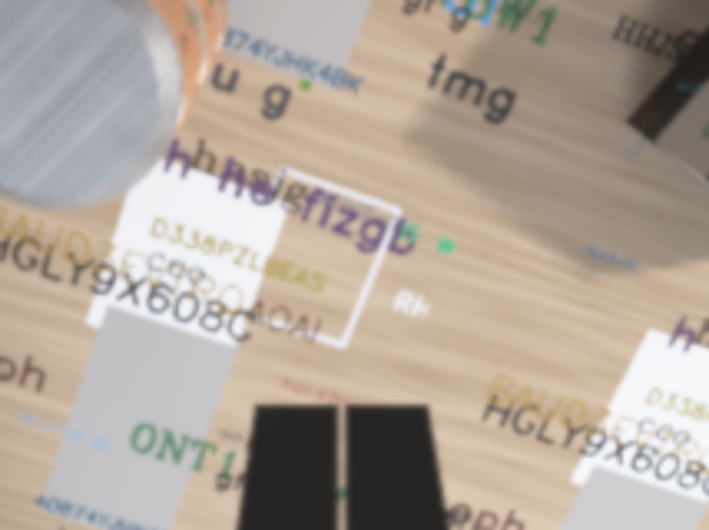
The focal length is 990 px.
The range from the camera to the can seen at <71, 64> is 19.1 centimetres.
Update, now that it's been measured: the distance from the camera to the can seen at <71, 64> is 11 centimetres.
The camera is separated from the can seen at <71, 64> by 11 centimetres.
